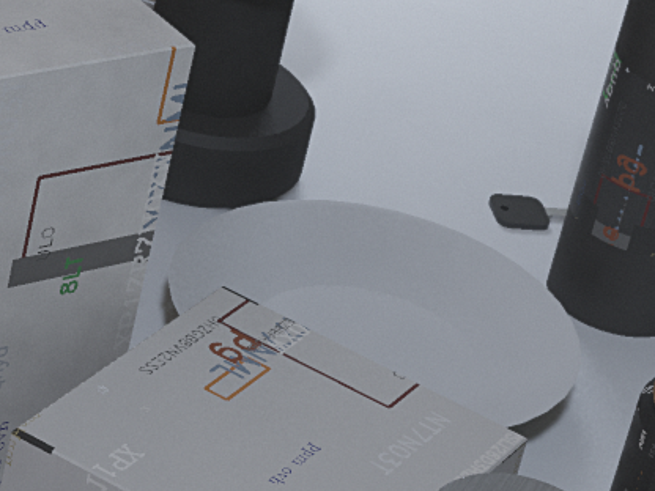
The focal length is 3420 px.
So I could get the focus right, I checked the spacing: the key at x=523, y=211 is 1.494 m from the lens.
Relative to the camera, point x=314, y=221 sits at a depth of 1.416 m.
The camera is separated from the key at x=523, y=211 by 1.494 m.
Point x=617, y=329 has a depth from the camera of 1.426 m.
